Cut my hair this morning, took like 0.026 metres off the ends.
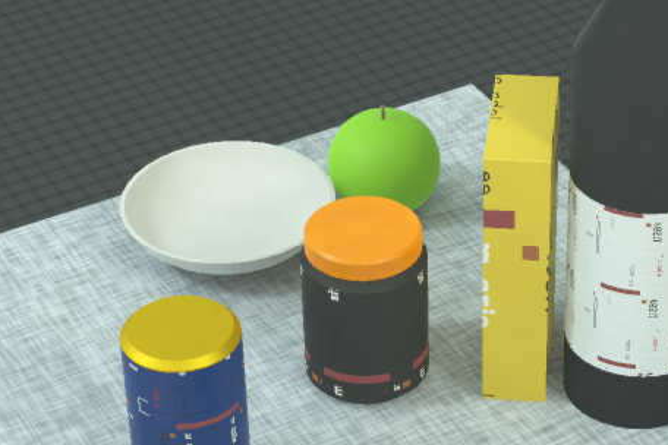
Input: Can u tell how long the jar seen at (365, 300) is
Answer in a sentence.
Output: It's 0.12 metres long.
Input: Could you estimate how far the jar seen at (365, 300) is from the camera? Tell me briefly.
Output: Looks like 1.38 metres.
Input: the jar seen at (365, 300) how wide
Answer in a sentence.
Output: It's about 0.07 metres across.
